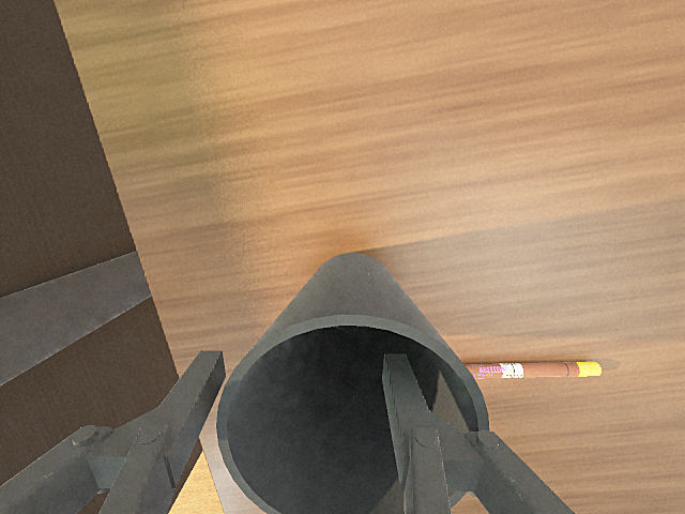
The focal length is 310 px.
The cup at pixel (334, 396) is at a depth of 148 mm.
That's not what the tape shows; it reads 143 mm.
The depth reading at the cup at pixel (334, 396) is 143 mm.
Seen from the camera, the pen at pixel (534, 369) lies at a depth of 191 mm.
